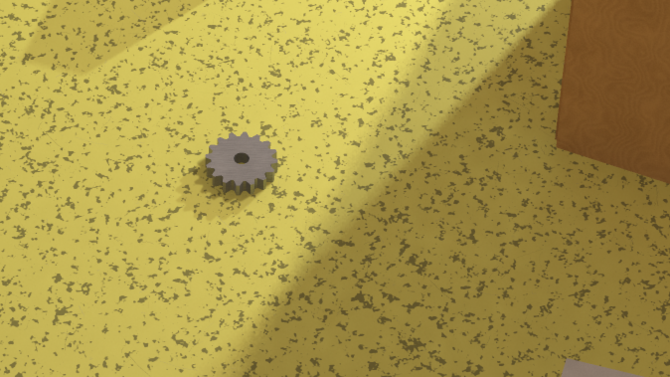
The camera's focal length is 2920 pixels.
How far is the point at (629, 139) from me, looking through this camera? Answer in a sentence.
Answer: The distance between the lens and the point at (629, 139) is 6.7 ft.
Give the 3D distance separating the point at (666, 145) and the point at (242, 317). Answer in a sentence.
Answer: The straight-line distance between the point at (666, 145) and the point at (242, 317) is 1.1 ft.
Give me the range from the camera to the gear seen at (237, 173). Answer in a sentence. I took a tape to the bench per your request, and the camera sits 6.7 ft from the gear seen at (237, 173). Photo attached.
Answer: The gear seen at (237, 173) has a depth from the camera of 6.7 ft.
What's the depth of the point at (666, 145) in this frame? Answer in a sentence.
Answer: Along the camera's viewing axis, the point at (666, 145) is 6.7 ft out.
